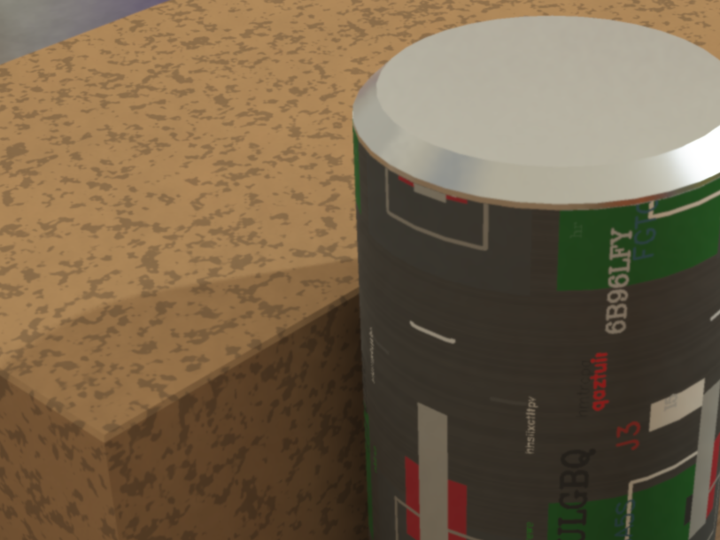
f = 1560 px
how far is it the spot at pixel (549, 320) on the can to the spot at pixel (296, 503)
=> 82 millimeters
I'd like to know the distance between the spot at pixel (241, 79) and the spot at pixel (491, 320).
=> 151 millimeters
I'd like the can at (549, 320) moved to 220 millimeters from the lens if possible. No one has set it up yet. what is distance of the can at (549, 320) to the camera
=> 238 millimeters
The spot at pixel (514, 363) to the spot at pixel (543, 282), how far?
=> 16 millimeters
